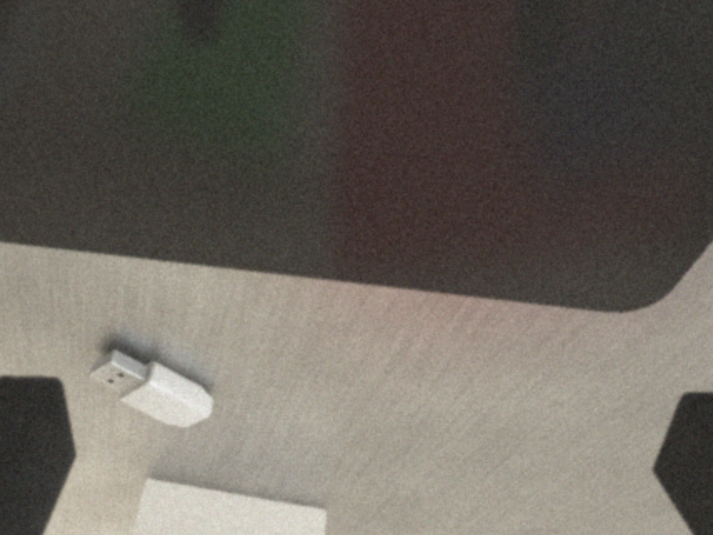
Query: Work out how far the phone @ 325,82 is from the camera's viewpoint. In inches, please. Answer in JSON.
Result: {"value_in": 3.9}
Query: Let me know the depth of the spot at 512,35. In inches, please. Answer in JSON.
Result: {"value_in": 3.7}
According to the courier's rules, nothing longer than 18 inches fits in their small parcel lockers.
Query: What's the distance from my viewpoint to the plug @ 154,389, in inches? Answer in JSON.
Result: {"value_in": 6.9}
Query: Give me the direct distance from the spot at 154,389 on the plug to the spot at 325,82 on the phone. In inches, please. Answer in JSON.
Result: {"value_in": 4.4}
